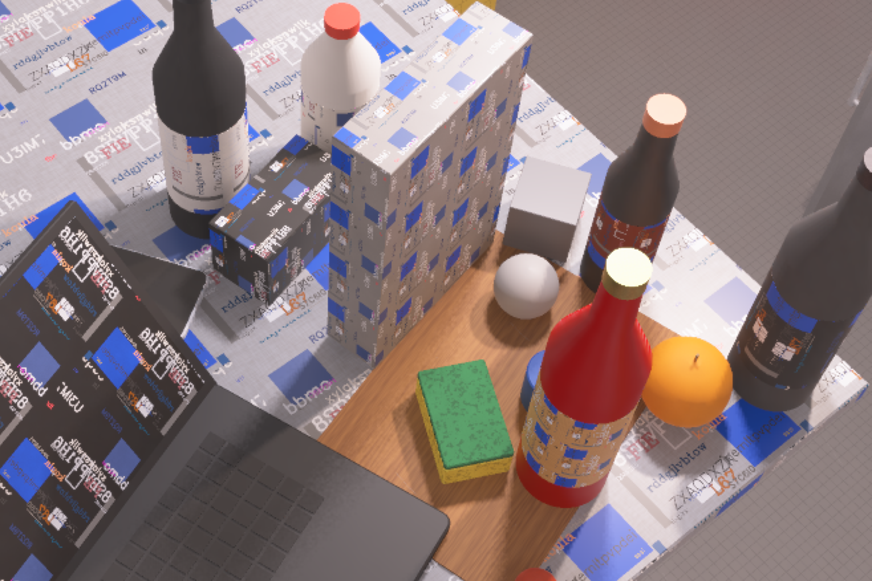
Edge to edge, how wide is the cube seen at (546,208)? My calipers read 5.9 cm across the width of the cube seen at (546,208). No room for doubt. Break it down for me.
Actual size = 5.9 cm, as given
No estimate is needed, so the answer is 5.9 cm.
